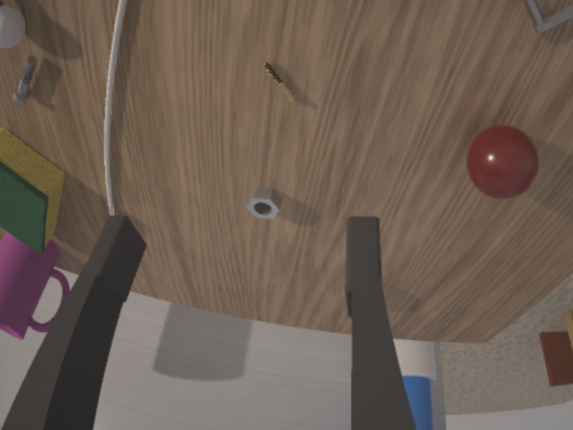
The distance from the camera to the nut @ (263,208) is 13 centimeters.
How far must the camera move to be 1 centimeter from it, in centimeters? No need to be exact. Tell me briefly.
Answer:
That comes to 12 centimeters.
